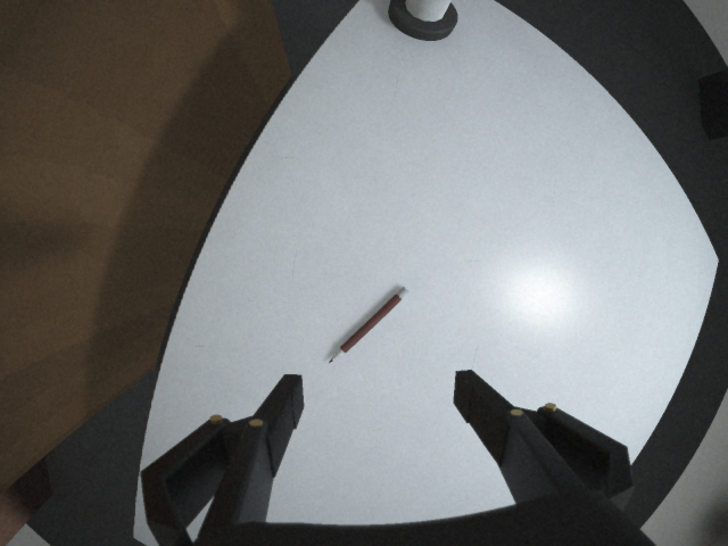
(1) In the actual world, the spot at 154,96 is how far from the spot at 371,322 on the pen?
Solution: 55.1 cm.
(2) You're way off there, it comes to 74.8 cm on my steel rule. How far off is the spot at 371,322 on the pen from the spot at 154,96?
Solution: 74.8 cm.
